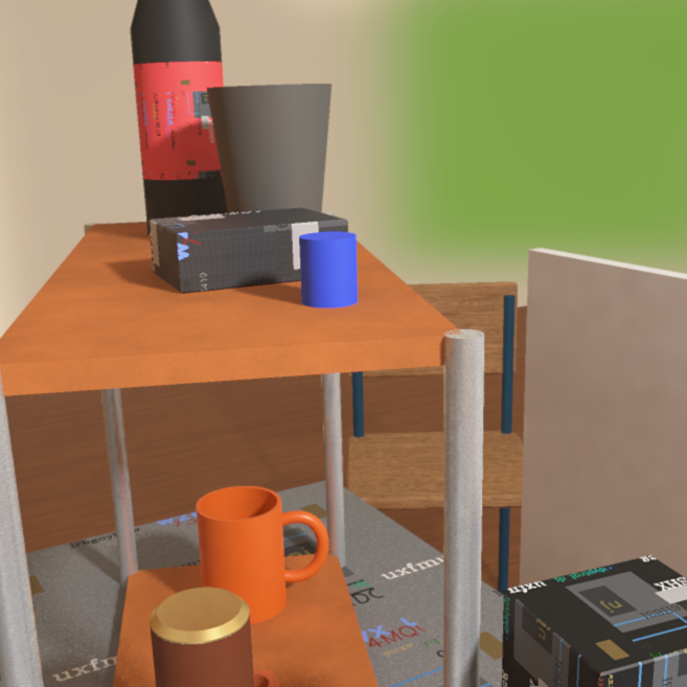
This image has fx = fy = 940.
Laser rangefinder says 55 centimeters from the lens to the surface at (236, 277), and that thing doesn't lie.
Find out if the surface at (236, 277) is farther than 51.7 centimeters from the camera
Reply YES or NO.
YES.
